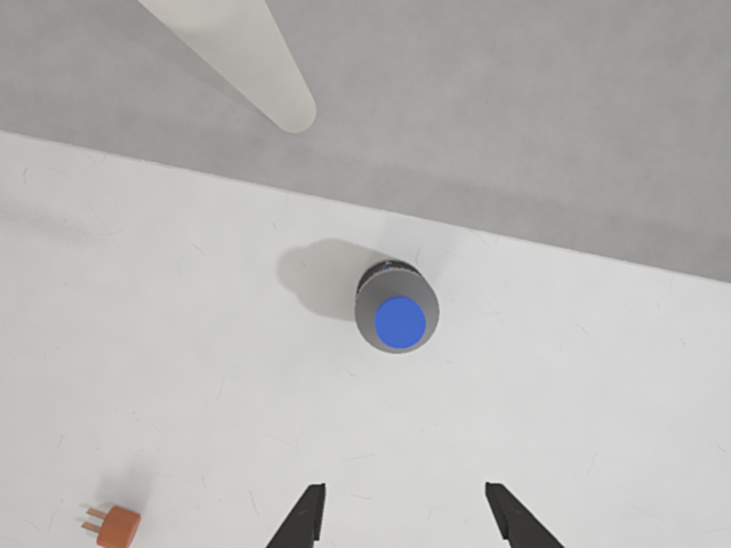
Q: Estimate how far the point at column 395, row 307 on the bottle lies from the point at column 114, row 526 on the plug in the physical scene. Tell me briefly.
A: Somewhere around 301 millimetres.
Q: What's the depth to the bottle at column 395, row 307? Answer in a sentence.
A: It's roughly 327 millimetres from the lens.
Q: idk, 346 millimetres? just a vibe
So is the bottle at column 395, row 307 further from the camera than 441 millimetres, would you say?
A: no
